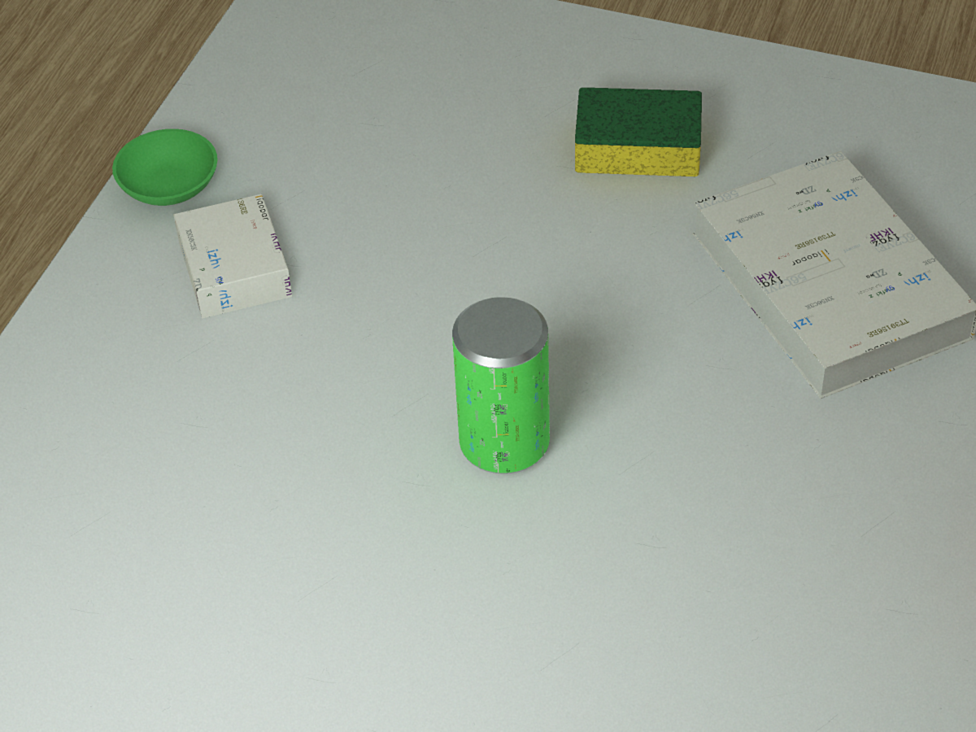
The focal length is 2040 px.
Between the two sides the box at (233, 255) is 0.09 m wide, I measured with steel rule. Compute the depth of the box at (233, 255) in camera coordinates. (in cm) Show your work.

True span = 9.0 cm (from the question)
Endpoints: (186, 267), (278, 244)
Apparent span = √((278 − 186)² + (267 − 244)²) = 95 px
Distance from the camera = focal length × true span / apparent span = 2040 × 9.0 / 95 = 193.3 cm
